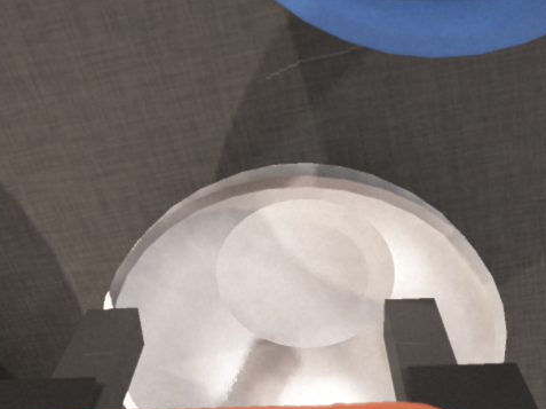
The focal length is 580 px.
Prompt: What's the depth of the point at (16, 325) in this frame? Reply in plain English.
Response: 22.3 cm from the camera.

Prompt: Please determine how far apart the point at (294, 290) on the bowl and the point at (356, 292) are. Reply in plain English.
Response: Close to 2.1 cm.

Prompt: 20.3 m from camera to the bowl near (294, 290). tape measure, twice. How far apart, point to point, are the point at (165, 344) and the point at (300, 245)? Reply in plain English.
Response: They're about 5.4 cm apart.

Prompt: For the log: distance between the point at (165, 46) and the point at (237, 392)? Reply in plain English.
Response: My estimate is 11.9 cm.

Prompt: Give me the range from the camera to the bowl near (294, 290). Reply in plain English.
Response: 20.3 m can't be right. It looks like about 20.3 cm.

